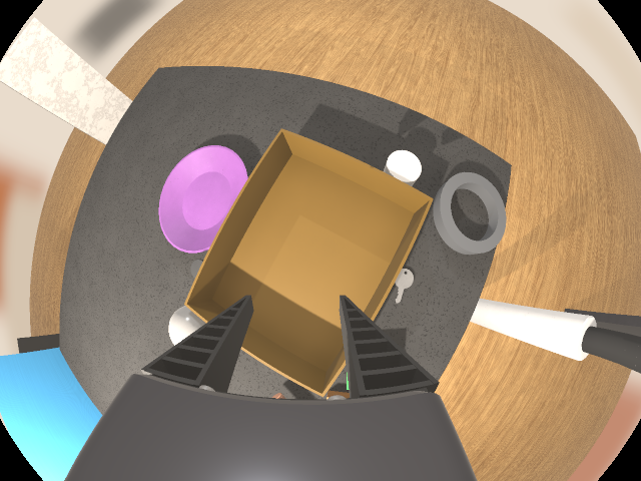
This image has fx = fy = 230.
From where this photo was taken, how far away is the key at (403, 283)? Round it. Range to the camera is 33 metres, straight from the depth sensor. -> Roughly 0.26 metres. The 33 metres figure must have the wrong number or unit.
